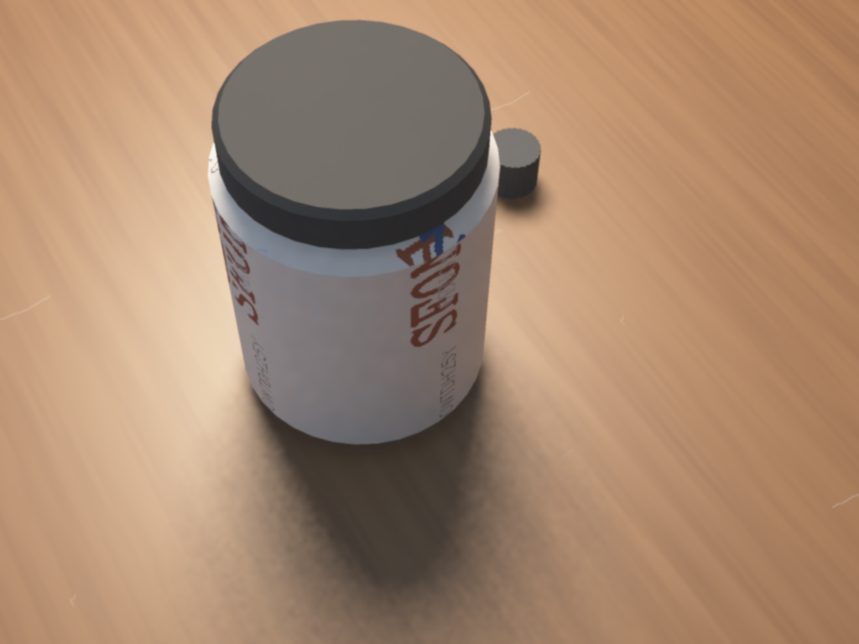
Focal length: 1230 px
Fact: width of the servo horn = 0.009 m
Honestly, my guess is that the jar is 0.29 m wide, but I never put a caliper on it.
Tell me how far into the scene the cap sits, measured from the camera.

0.435 m

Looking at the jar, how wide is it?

0.075 m

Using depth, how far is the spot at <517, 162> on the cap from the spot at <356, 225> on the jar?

0.147 m

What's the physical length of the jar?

0.126 m

